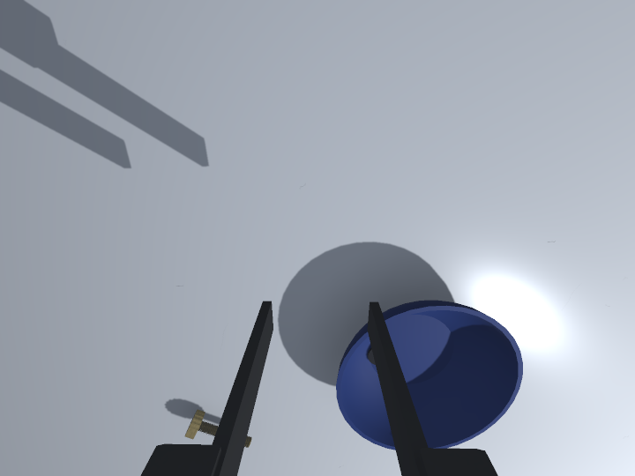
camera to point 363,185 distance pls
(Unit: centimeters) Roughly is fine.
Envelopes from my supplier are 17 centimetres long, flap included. 17 centimetres
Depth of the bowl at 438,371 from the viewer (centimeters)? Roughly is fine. 22 centimetres
